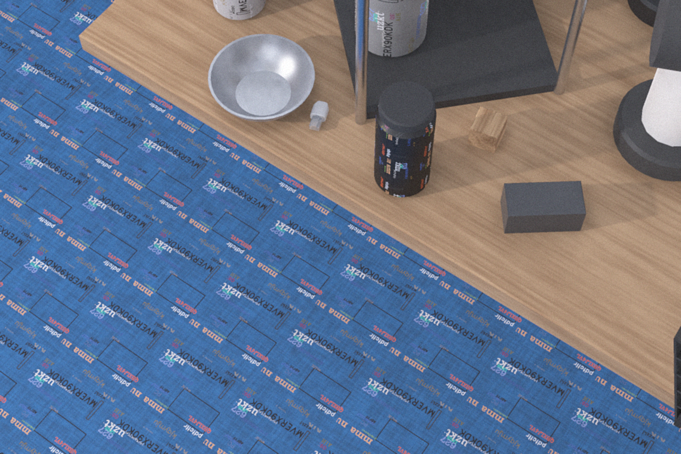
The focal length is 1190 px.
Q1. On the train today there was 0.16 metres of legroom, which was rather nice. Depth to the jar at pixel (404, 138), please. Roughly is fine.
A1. 1.2 metres

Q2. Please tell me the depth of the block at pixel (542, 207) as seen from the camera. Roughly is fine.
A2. 1.3 metres

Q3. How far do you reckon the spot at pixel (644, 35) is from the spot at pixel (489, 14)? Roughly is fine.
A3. 0.2 metres

